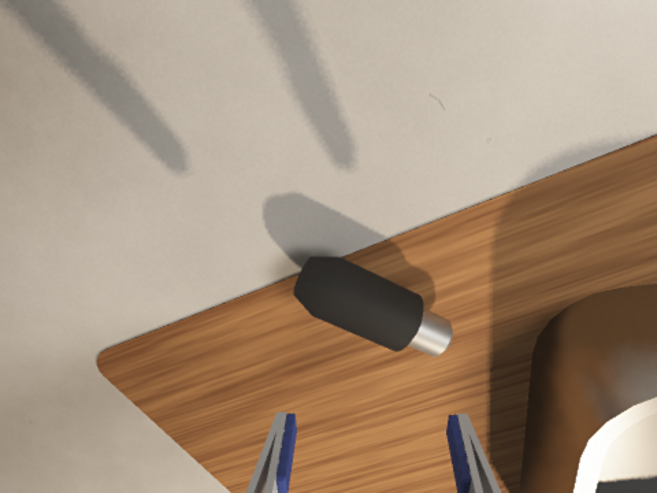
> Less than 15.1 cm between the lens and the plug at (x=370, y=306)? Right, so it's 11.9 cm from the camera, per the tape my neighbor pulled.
Yes.
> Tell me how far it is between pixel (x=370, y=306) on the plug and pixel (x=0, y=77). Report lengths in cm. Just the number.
10.3
